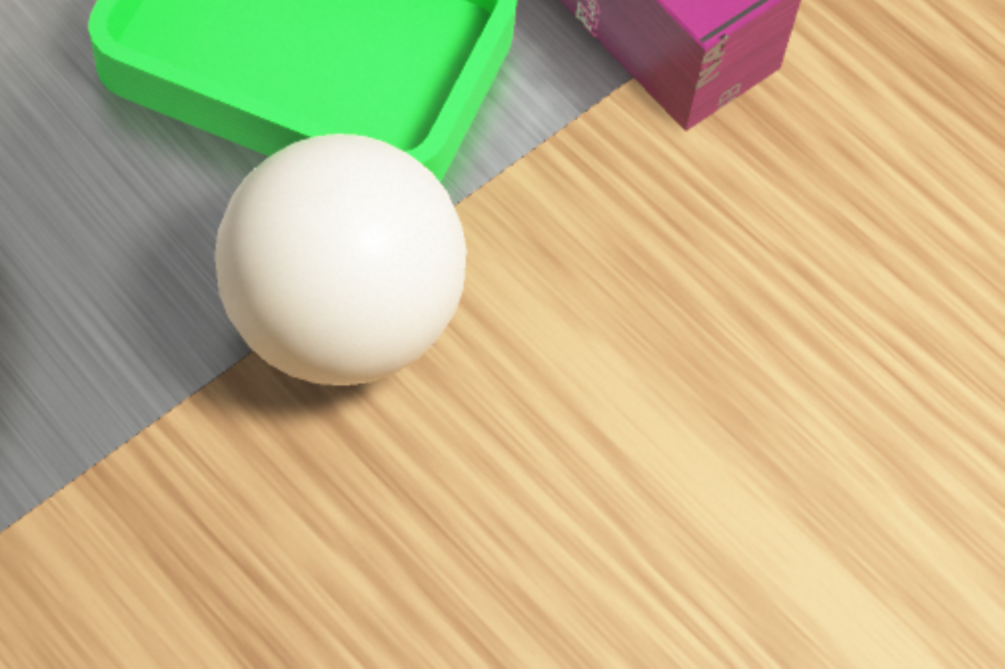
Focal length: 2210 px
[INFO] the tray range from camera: 66.3 centimeters
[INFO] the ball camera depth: 55.4 centimeters
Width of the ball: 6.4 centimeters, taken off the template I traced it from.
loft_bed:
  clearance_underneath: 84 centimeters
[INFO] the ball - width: 6.4 centimeters
